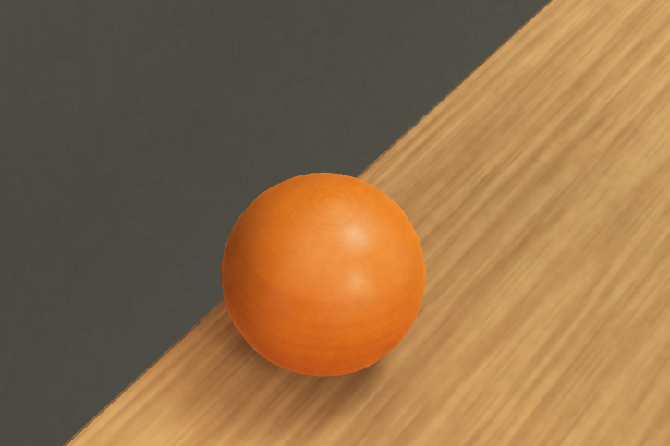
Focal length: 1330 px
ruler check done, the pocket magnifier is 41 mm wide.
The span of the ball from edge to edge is 64 mm.
